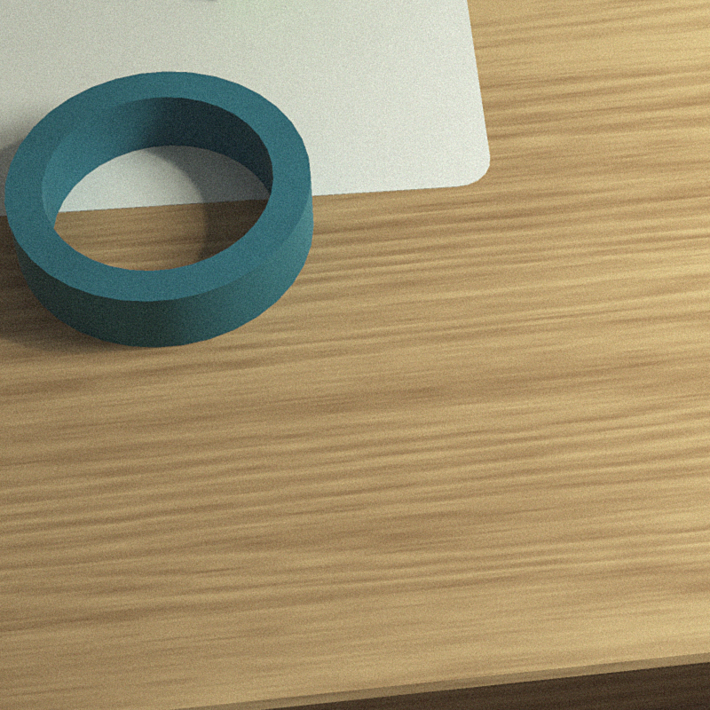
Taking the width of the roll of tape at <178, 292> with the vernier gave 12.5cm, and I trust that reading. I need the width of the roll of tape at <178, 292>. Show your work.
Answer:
Physical size = 12.5 cm (your figure)
Answer: 12.5 cm
